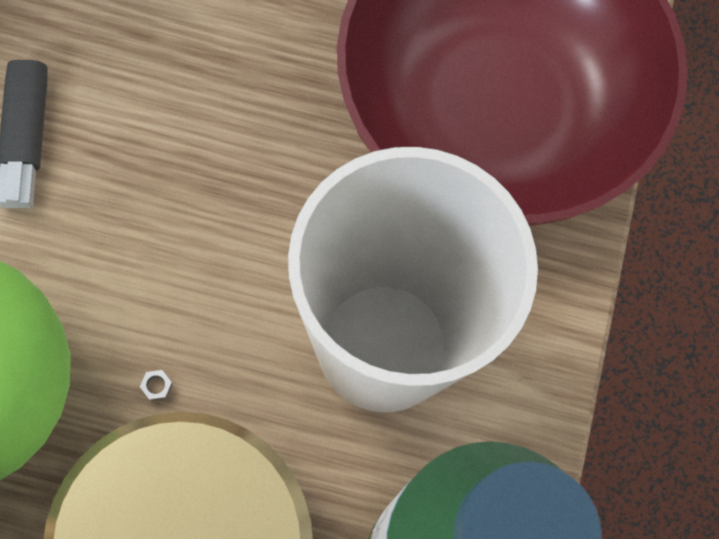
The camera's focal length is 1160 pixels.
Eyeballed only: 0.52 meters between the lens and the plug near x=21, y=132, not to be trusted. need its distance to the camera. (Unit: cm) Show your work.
Actual size: about 5.7 cm
Opposite edges: (14, 207), (27, 60)
Size in pixels = sqrt((27 - 14)^2 + (207 - 60)^2) = 148 px
Distance = focal length * actual size / size in pixels = 1160 * 5.7 / 148 = 44.7 cm
